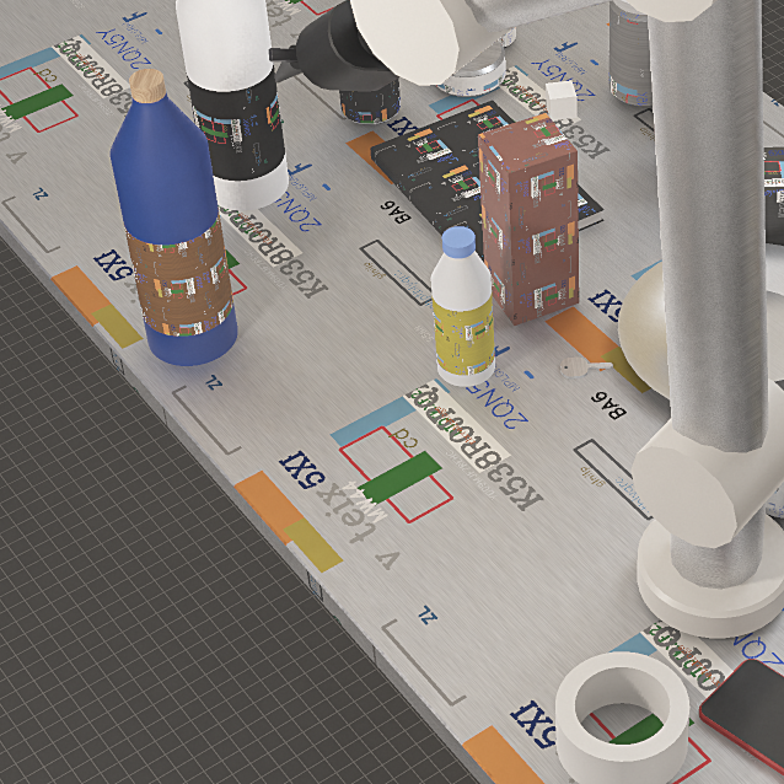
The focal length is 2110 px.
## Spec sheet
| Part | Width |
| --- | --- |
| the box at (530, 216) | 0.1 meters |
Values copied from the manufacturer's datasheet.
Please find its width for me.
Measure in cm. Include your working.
Physical size = 10.0 cm (as stated)
There's nothing to calculate: the width is 10.0 cm.
